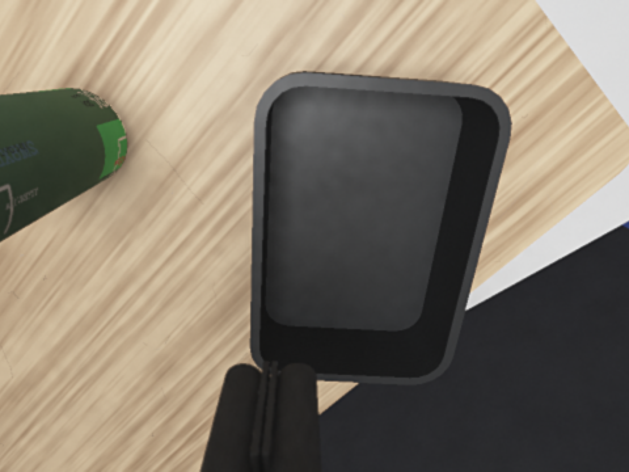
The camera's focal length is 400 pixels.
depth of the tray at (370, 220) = 256 millimeters
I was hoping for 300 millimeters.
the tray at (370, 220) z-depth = 256 millimeters
